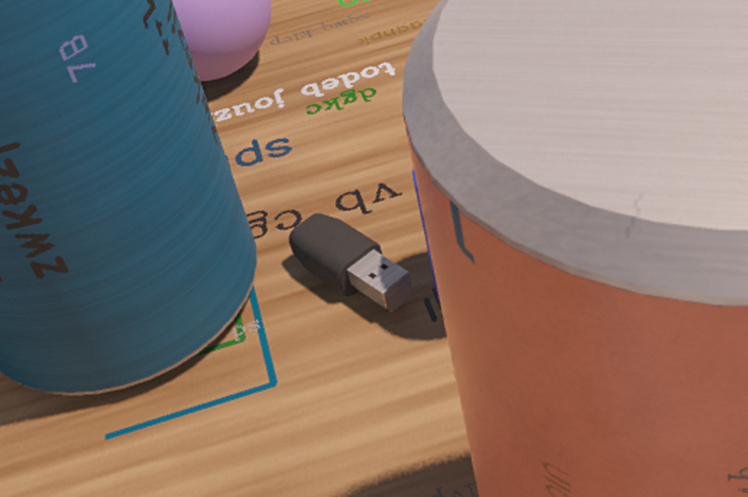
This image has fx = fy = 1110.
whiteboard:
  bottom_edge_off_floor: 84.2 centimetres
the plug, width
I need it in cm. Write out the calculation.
Distance ≈ 24.7 cm
Endpoints: (334, 287), (368, 238)
Size in the image = sqrt((368 - 334)^2 + (287 - 238)^2) = 60 px
Physical size = distance * size in the image / focal length = 24.7 * 60 / 1110 = 1.3 cm
